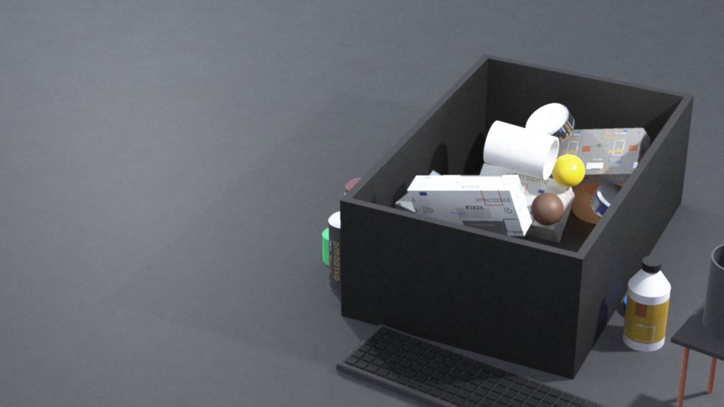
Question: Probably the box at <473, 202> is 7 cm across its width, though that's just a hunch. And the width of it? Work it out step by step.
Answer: Distance from the camera ≈ 245.0 cm
Opposite edges: (469, 176), (469, 226)
Size in pixels = 226 − 176 = 50 px
Focal length ≈ 1560 px
Physical size = distance from the camera × size in pixels / focal length = 245.0 × 50 / 1560 = 7.9 cm
